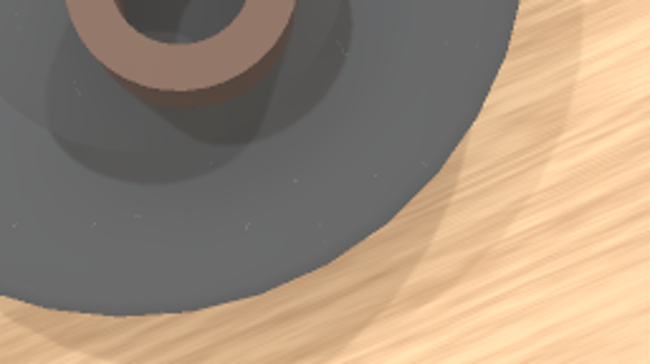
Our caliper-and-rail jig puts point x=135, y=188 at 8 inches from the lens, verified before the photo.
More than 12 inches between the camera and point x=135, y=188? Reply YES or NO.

NO.

